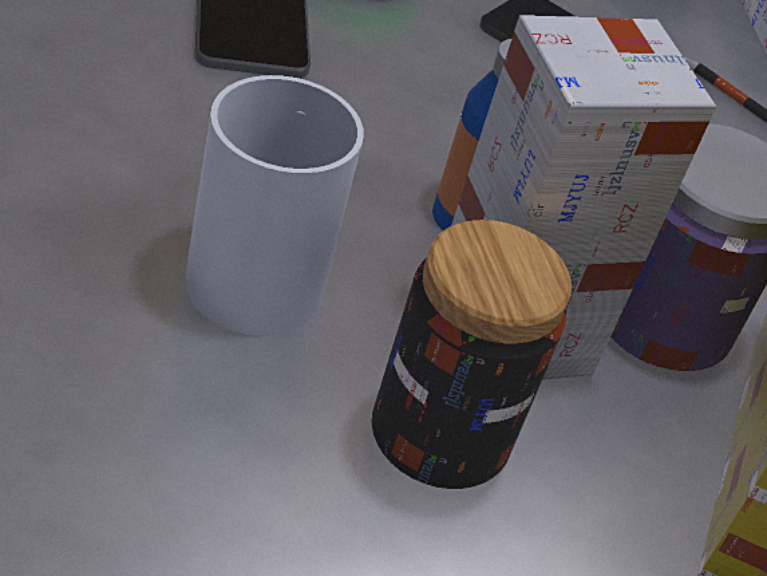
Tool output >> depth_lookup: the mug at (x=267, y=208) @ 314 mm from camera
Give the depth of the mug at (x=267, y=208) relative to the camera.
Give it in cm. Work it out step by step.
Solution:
Depth = 31.4 cm (given)
Answer: 31.4 cm
